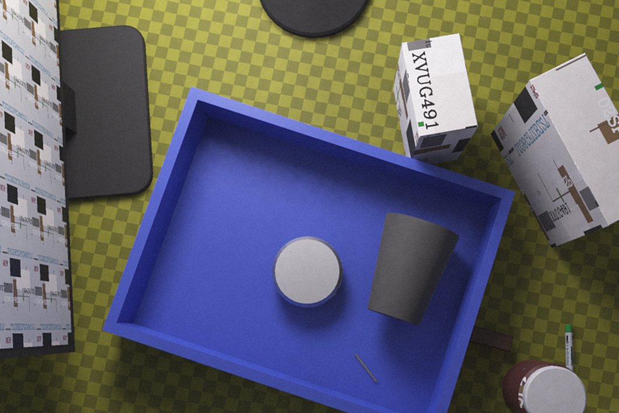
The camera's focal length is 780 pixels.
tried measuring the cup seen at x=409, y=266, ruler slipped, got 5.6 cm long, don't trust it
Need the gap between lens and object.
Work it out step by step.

Physical size ≈ 11.6 cm
Edge pixels: (392, 317), (424, 220)
Size in the image = sqrt((424 - 392)^2 + (317 - 220)^2) = 102 px
Depth = focal length * physical size / size in the image = 780 * 11.6 / 102 = 88.7 cm
